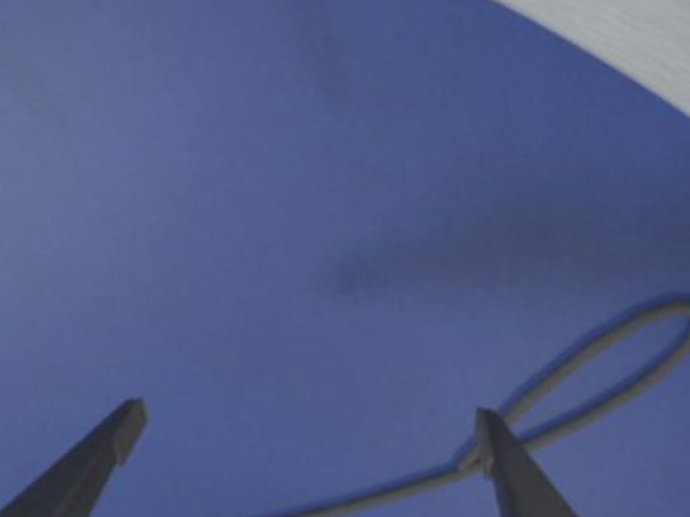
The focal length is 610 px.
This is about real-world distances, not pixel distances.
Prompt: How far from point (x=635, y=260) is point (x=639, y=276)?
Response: 0.006 meters.

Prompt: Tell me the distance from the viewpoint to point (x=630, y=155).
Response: 0.157 meters.

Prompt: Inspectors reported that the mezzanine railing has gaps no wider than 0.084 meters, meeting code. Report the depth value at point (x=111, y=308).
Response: 0.172 meters.

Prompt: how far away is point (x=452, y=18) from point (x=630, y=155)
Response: 0.063 meters.

